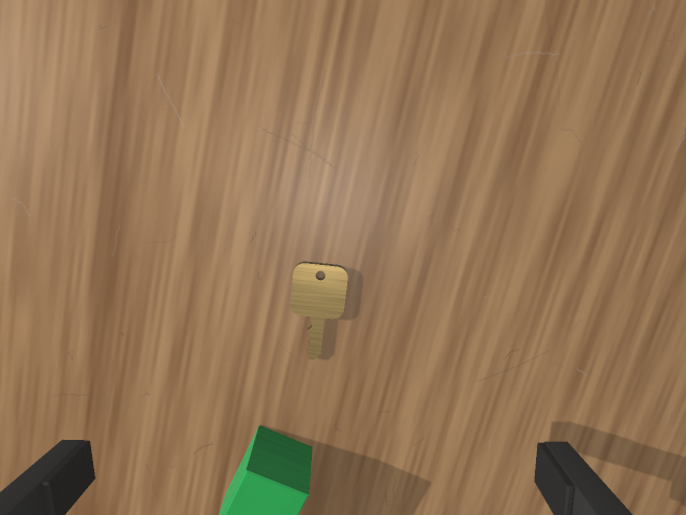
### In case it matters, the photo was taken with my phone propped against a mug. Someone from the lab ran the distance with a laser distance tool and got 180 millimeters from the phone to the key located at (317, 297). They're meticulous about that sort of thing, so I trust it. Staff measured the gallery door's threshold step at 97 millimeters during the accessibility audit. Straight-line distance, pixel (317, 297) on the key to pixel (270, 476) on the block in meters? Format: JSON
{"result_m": 0.072}

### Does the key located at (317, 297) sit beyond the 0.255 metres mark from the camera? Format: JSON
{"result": false}

